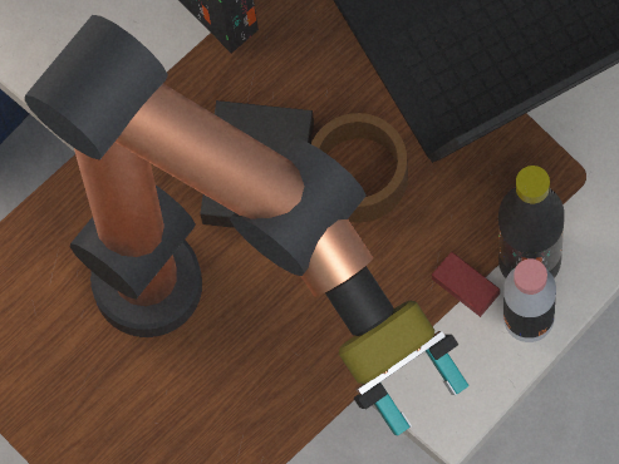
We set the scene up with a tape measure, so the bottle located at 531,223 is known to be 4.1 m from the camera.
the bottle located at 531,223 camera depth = 4.1 m.
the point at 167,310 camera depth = 4.27 m.
